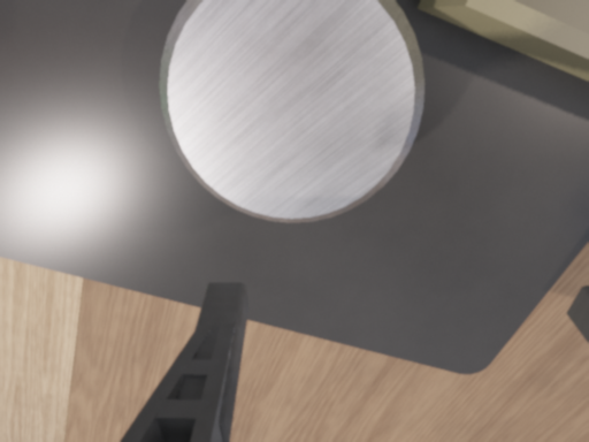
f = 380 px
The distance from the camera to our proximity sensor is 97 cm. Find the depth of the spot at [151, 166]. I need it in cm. About 16.8 cm
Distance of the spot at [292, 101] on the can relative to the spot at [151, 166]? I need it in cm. About 8.1 cm
